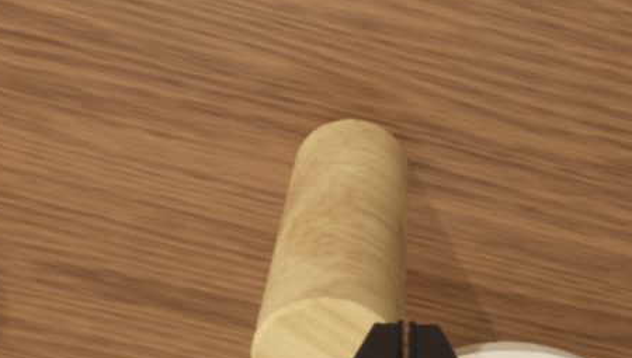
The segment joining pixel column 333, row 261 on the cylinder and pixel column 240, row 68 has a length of 77 millimetres.
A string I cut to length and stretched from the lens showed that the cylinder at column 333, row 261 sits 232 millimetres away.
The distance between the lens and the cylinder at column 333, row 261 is 232 millimetres.
